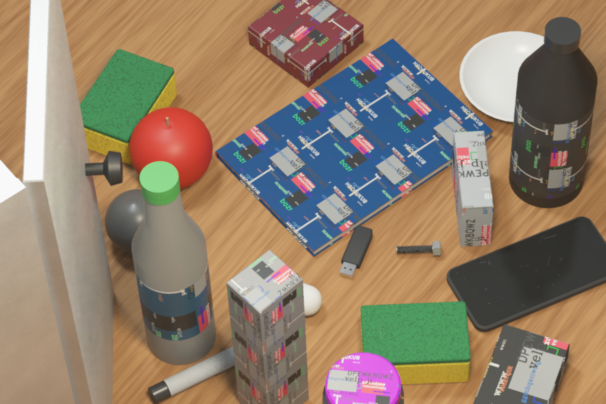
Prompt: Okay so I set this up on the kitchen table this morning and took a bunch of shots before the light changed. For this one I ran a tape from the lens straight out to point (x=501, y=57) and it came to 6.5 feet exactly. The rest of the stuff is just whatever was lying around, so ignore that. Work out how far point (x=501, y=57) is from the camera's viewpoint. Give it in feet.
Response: 6.5 feet

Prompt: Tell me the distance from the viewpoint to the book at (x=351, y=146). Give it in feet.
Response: 6.3 feet

